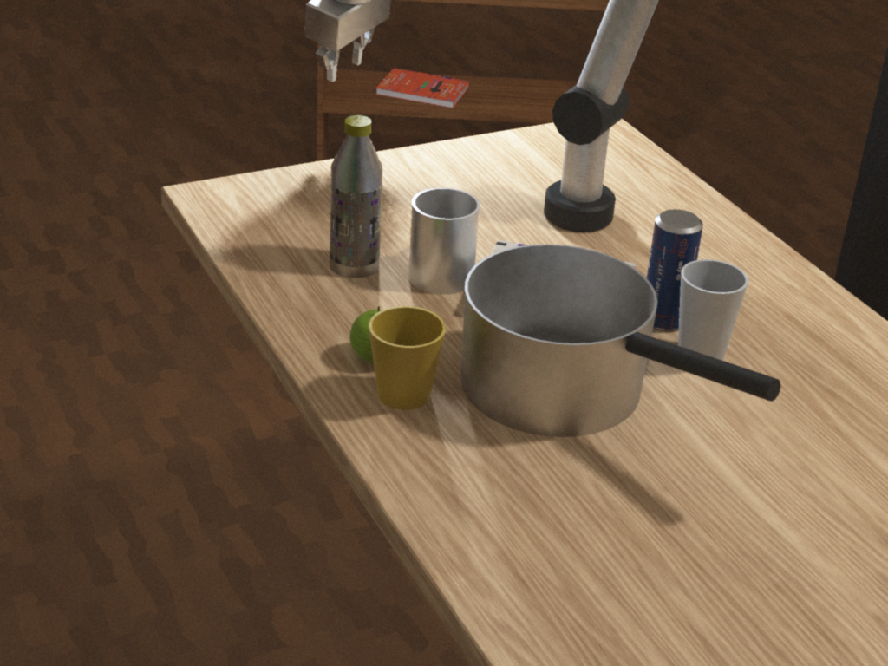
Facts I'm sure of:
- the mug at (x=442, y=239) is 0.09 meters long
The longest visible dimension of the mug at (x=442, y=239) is 0.09 meters.
